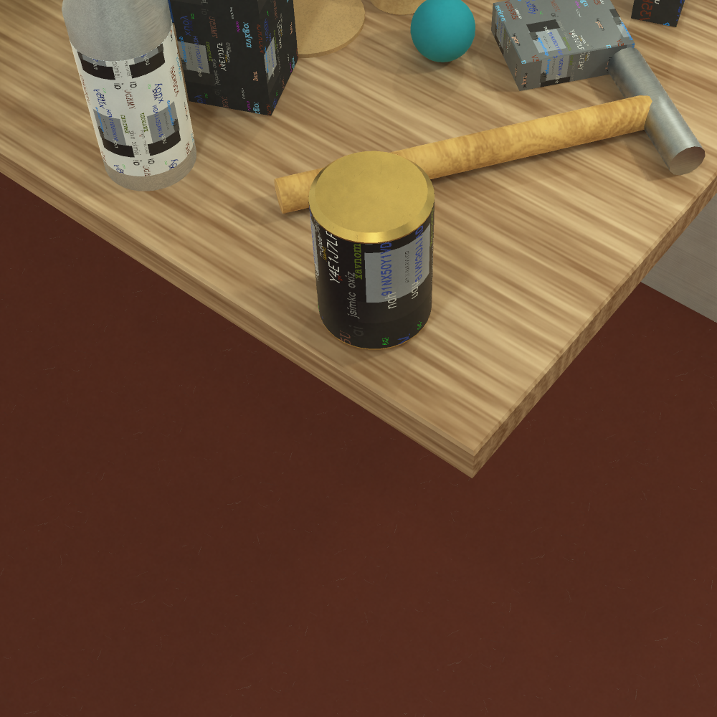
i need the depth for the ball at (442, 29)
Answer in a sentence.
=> In camera coordinates, the ball at (442, 29) has a depth of 907 mm.
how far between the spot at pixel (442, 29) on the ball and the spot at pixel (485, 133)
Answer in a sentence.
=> The spot at pixel (442, 29) on the ball and the spot at pixel (485, 133) are 101 mm apart.
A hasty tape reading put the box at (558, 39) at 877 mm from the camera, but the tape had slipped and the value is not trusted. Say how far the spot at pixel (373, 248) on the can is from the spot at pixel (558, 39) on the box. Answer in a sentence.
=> The spot at pixel (373, 248) on the can and the spot at pixel (558, 39) on the box are 311 mm apart.
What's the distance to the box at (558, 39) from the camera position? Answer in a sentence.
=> The z-distance from the camera to the box at (558, 39) is 914 mm.
